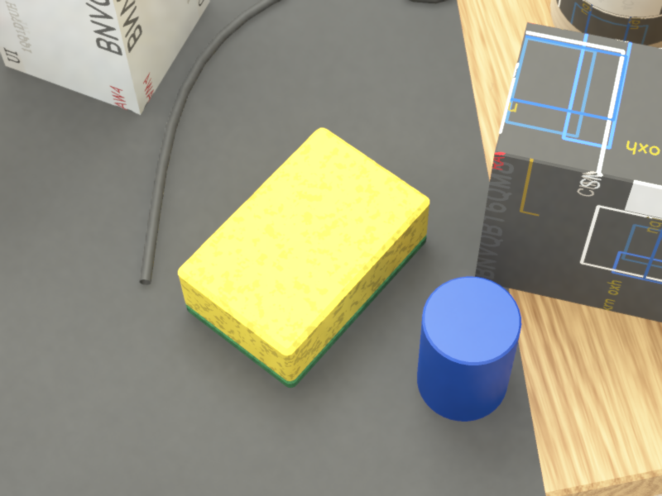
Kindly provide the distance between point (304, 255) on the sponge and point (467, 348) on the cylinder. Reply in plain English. About 84 mm, straight-line.
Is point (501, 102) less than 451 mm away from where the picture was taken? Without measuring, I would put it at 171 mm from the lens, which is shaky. No.
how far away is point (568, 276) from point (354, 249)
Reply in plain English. ~89 mm
